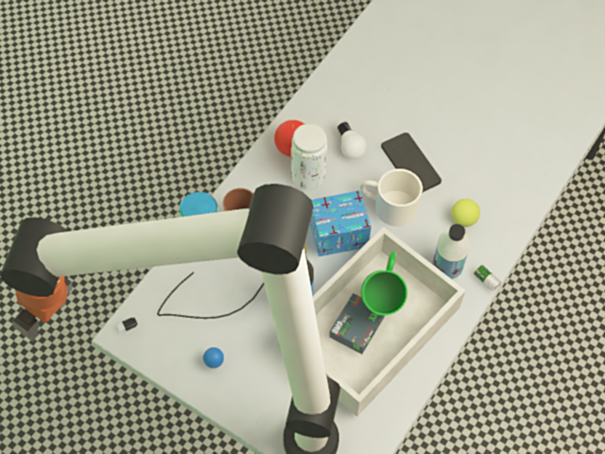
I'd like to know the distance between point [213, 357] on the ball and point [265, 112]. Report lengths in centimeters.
150 cm
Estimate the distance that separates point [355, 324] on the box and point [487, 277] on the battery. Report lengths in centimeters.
28 cm
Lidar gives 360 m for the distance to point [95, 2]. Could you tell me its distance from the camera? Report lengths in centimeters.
Roughly 359 cm. The 360 m figure must have the wrong number or unit.
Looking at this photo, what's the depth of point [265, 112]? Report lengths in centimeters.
338 cm
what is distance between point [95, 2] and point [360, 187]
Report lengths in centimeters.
176 cm
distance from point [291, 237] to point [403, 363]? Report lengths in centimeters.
79 cm
